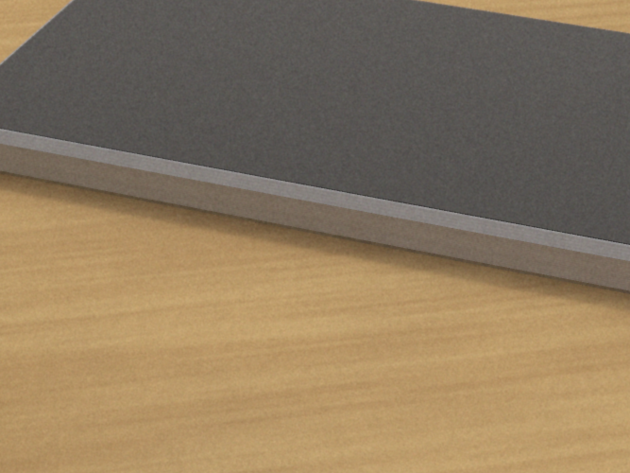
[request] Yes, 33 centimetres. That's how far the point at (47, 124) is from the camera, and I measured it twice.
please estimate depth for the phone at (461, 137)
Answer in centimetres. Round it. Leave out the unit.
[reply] 33
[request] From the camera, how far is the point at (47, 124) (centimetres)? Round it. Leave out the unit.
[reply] 33
